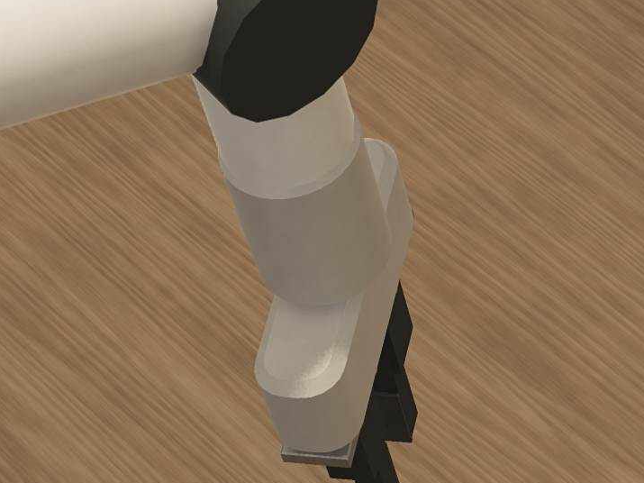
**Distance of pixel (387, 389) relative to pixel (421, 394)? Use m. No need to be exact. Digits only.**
1.26

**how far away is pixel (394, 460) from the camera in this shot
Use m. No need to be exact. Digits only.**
2.1

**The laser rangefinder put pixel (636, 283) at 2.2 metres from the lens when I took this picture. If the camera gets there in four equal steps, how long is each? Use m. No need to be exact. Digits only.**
0.55

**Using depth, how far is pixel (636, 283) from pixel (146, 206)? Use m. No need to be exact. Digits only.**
0.47

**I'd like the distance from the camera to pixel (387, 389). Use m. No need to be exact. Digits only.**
0.88

